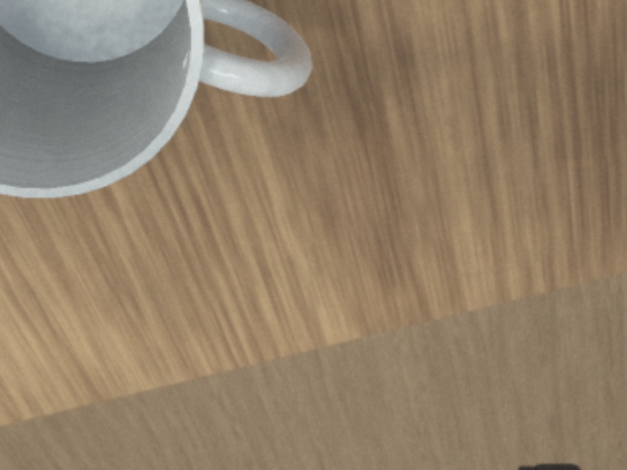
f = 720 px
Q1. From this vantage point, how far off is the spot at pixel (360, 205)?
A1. 32.8 cm

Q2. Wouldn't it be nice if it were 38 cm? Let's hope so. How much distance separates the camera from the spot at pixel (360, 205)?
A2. 32.8 cm

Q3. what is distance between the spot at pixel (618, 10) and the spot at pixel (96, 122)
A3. 20.2 cm

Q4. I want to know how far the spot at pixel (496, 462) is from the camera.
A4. 161.9 cm

